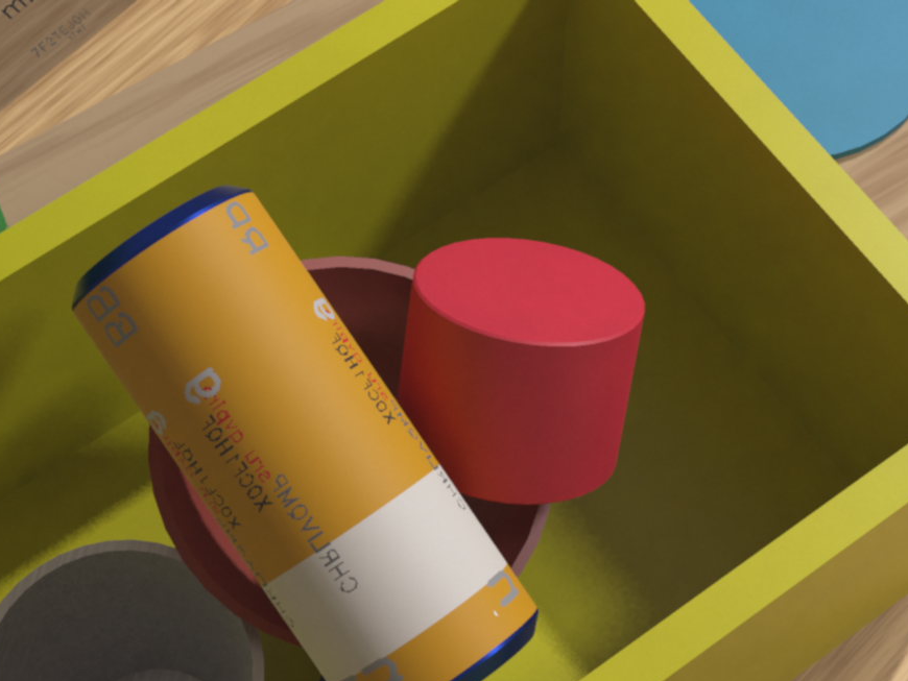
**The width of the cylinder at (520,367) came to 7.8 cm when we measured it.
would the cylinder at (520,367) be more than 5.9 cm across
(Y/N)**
Y

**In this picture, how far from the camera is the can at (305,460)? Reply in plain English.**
It's 69.6 cm away.

